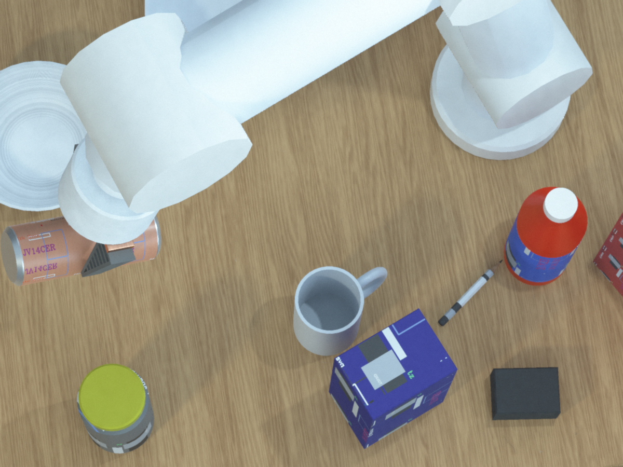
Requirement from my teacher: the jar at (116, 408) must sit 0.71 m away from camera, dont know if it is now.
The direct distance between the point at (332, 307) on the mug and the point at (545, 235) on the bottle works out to 0.24 m.
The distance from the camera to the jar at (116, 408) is 1.97 m.
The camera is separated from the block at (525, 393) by 2.08 m.
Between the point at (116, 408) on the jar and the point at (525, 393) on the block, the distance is 0.4 m.
